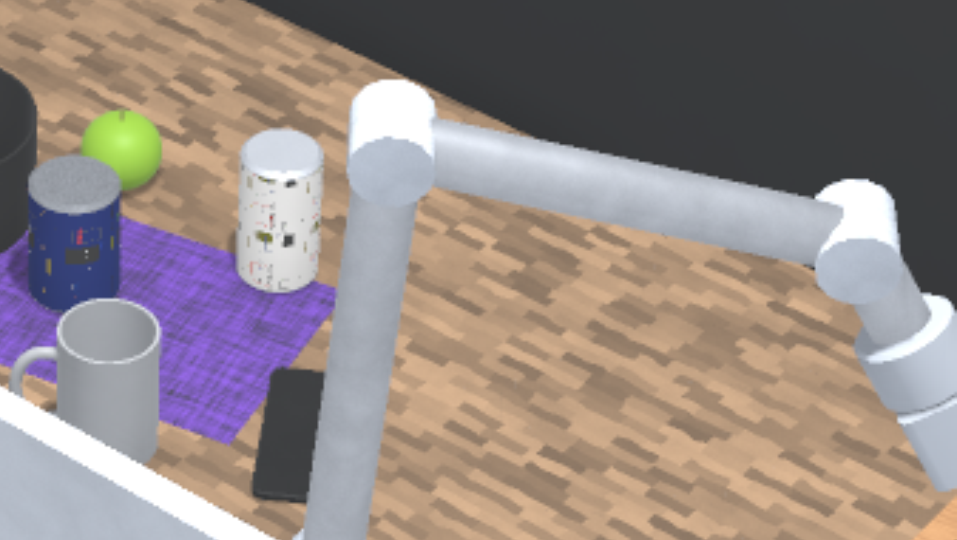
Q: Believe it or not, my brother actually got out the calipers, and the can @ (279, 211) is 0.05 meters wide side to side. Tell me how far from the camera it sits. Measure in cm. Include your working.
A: True size ≈ 5.0 cm, as given
Endpoints: (241, 209), (320, 211)
Size in pixels = sqrt((320 - 241)^2 + (211 - 209)^2) = 79 px
Focal length ≈ 4040 px
Distance = focal length * true size / size in pixels = 4040 * 5.0 / 79 = 255.7 cm
